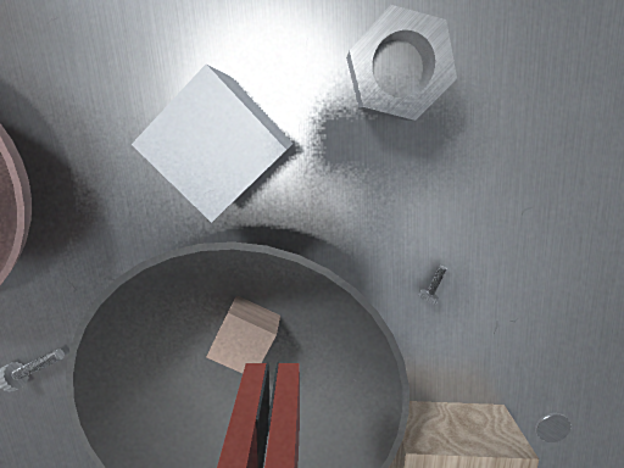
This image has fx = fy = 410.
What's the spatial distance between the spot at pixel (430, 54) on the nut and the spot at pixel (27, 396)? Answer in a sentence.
It's about 27.4 centimeters.
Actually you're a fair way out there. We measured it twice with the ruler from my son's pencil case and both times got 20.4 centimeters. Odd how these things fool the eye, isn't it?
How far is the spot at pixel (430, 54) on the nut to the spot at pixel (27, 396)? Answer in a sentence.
It comes to 20.4 centimeters.
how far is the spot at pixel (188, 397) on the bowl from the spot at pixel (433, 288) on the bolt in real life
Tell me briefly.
10.5 centimeters
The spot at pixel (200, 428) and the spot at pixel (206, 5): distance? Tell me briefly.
Straight line: 15.4 centimeters.
